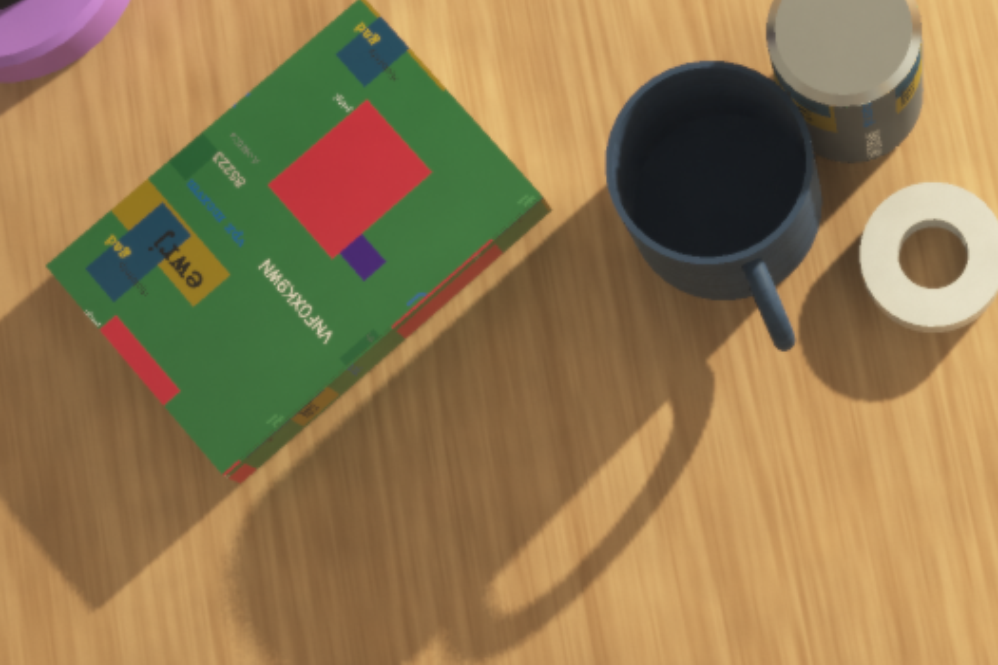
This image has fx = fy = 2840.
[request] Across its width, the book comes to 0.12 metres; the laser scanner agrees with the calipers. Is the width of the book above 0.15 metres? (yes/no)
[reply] no
